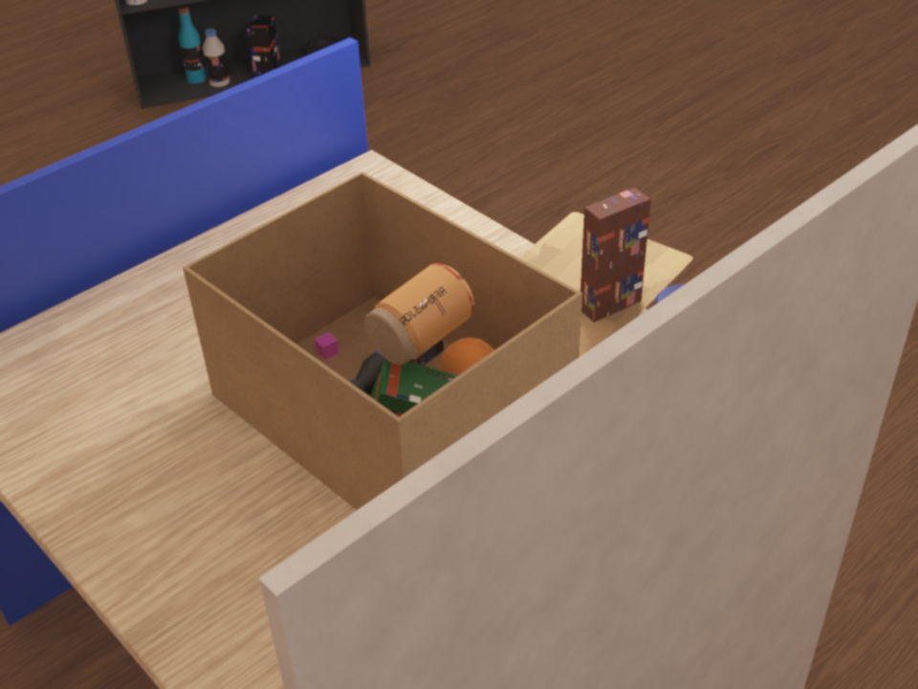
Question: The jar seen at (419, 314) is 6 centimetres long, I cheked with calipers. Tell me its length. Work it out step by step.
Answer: True size = 6.0 cm (from the question)
So the length is 6.0 cm.
